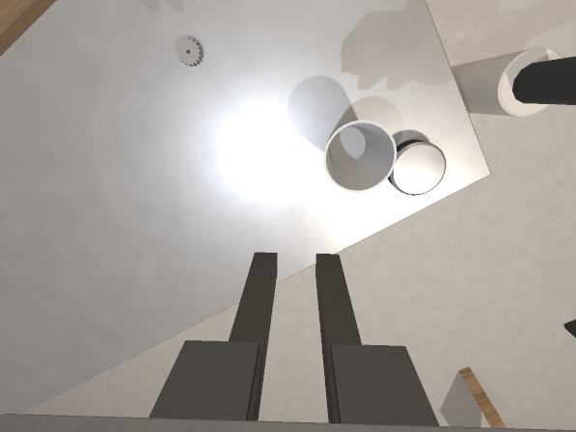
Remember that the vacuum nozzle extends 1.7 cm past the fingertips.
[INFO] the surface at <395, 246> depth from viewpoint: 123.7 cm
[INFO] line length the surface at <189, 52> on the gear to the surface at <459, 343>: 171.1 cm
